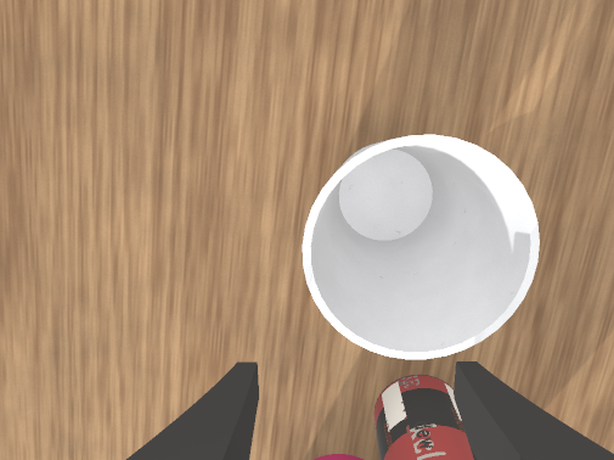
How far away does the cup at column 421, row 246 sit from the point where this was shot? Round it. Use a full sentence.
The cup at column 421, row 246 has a depth from the camera of 26 cm.
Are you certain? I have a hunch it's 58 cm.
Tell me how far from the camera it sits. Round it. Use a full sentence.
Seen from the camera, the cup at column 421, row 246 lies at a depth of 26 cm.
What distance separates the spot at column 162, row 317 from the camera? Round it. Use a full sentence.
Along the camera's viewing axis, the spot at column 162, row 317 is 30 cm out.
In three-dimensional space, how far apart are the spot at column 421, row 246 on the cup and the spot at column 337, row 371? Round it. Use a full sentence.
A straight line from the spot at column 421, row 246 on the cup to the spot at column 337, row 371 would be 10 cm long.
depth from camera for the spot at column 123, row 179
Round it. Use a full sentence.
The spot at column 123, row 179 is at a depth of 28 cm.
